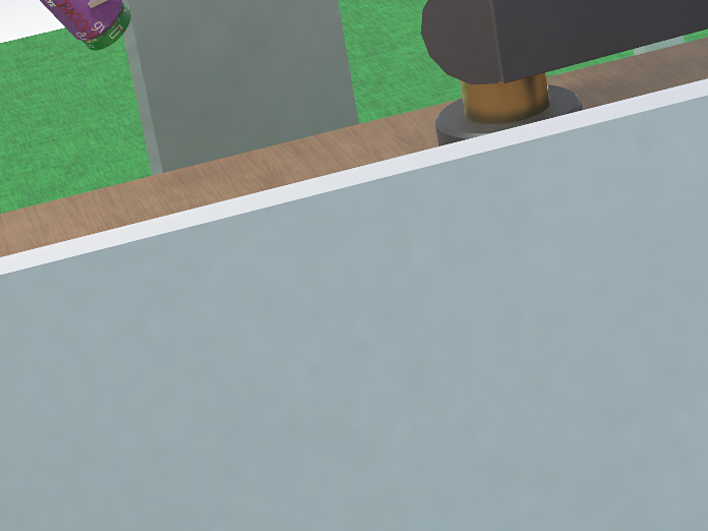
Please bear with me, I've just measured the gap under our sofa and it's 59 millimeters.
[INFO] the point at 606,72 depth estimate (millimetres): 2420
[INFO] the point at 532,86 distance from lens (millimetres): 2224
